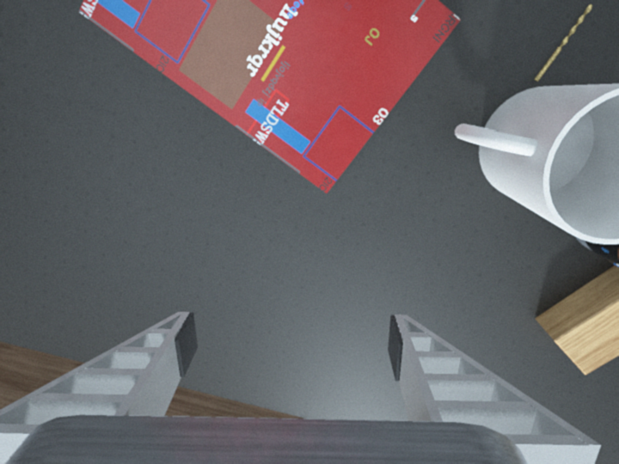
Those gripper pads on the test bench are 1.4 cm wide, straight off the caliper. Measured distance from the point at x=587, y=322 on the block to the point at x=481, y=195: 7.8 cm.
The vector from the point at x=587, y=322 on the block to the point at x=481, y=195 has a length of 7.8 cm.
